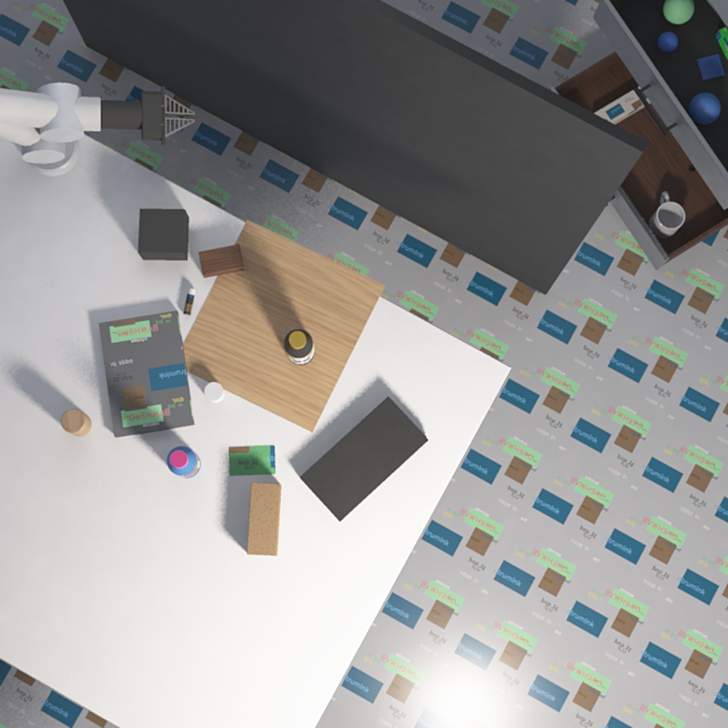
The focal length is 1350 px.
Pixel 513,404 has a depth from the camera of 330 cm.
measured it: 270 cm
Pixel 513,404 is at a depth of 270 cm.
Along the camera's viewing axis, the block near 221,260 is 206 cm out.
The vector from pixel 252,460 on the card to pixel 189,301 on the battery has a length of 26 cm.
